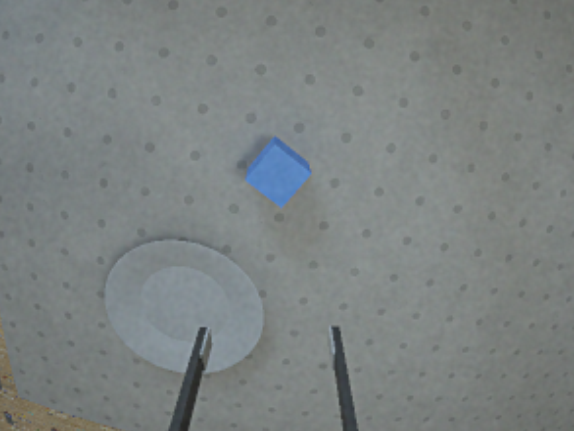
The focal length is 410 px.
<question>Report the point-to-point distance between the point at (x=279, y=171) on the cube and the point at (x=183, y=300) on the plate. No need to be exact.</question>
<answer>about 9 inches</answer>
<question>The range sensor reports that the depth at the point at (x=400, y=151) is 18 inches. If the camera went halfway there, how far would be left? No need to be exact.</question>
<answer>9 inches</answer>
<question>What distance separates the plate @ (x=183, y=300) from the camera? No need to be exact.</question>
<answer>about 20 inches</answer>
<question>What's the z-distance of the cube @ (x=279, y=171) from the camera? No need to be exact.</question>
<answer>about 16 inches</answer>
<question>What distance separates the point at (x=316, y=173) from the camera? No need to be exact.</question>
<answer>about 18 inches</answer>
